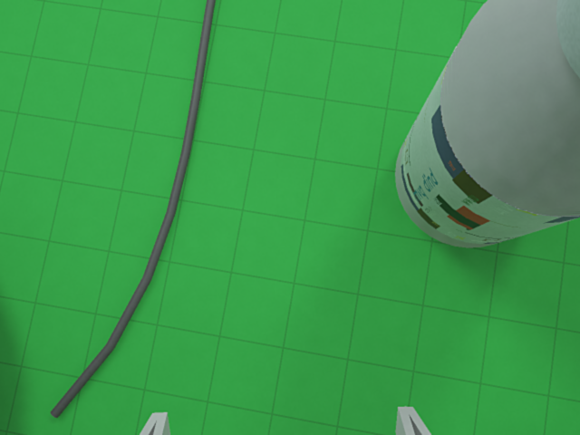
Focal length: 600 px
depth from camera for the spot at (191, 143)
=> 20.9 centimeters
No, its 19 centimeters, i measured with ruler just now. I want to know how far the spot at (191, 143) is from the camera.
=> 19 centimeters
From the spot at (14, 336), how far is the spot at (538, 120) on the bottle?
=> 16.3 centimeters
